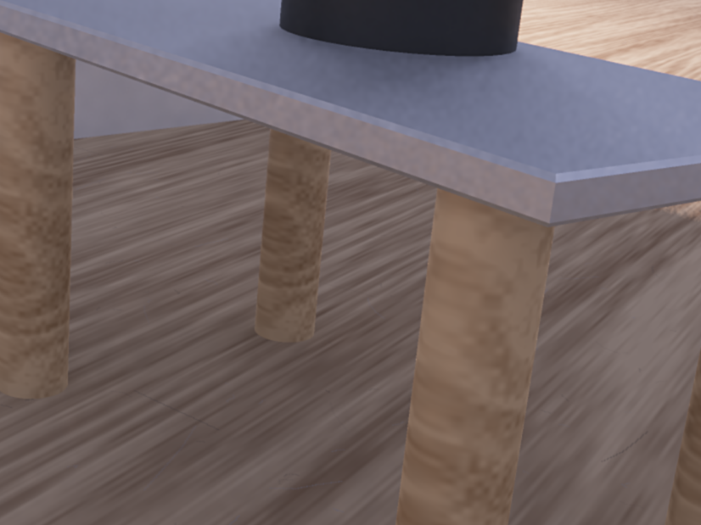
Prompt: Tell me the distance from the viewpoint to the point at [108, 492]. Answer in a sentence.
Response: The distance between the lens and the point at [108, 492] is 28.5 cm.

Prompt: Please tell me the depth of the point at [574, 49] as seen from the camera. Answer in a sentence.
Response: The depth of the point at [574, 49] is 119.2 cm.

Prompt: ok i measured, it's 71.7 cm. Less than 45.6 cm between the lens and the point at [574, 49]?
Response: no

